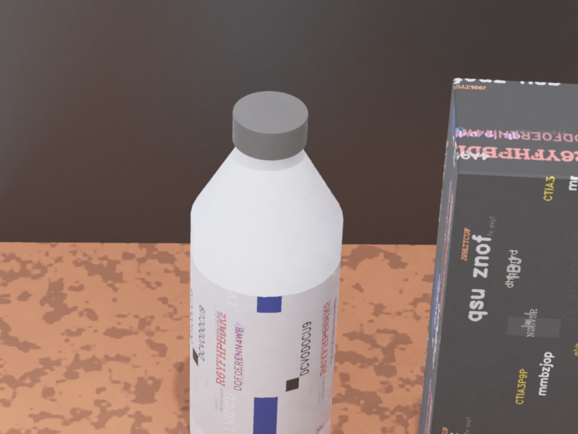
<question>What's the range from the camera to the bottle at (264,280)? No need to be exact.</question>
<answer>About 81 cm.</answer>
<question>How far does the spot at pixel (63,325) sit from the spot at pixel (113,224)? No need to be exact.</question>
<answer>About 7 cm.</answer>
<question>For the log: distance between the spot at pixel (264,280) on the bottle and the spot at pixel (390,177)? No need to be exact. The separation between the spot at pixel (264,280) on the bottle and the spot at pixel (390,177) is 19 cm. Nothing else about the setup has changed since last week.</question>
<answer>19 cm.</answer>
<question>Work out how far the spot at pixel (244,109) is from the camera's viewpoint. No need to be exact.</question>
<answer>About 80 cm.</answer>
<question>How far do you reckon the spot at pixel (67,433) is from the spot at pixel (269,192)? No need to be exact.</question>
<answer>About 17 cm.</answer>
